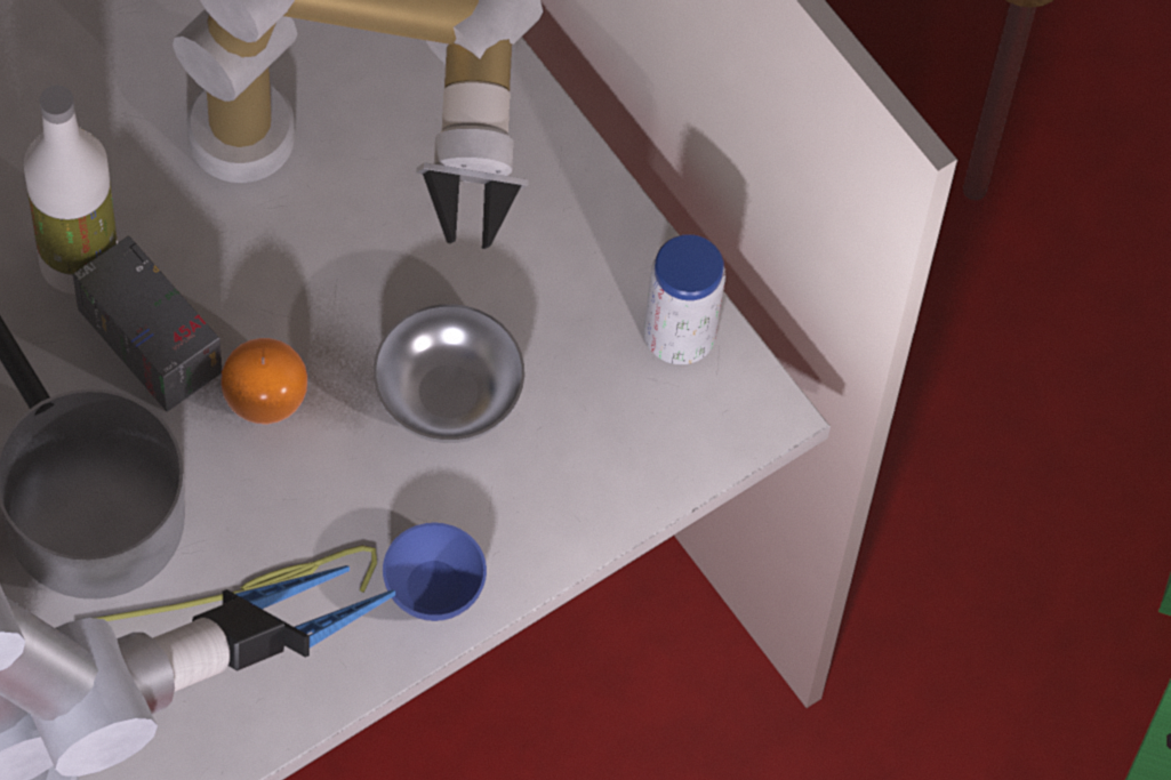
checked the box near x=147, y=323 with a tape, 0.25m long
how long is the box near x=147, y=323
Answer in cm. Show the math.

True span = 25.0 cm (your figure)
Answer: 25.0 cm
